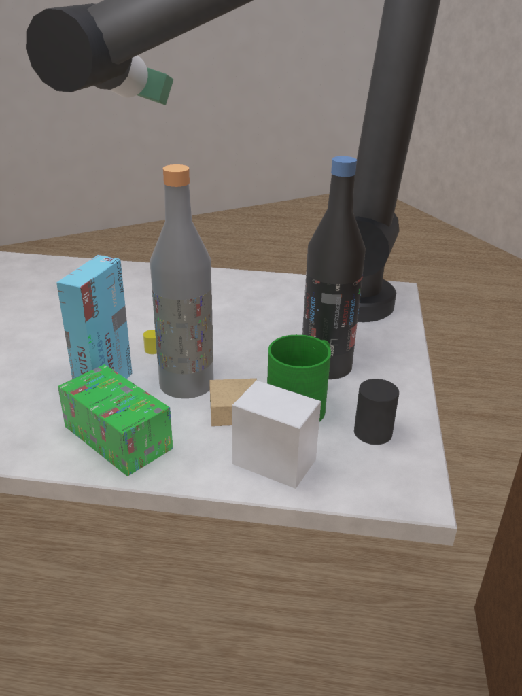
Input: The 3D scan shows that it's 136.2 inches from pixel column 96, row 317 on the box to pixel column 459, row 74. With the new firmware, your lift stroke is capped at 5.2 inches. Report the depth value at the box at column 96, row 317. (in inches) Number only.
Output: 31.3
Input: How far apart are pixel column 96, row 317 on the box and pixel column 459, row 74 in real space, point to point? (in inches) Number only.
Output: 136.2
